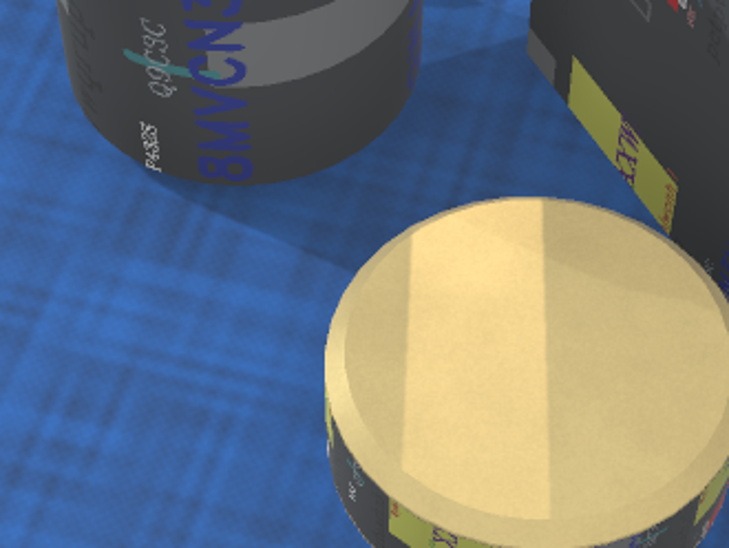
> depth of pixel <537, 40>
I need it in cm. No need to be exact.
54
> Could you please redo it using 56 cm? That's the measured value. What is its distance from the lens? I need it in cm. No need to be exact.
56
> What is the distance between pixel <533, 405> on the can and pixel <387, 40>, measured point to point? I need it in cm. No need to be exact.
10
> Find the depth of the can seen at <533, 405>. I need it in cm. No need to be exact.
47
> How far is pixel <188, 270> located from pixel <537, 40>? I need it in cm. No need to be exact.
10
